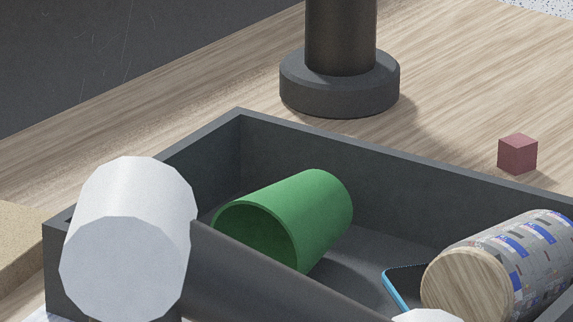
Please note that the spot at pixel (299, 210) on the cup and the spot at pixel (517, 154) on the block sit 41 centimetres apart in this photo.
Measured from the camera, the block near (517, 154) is 233 centimetres away.
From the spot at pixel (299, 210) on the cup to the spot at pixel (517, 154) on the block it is 41 centimetres.
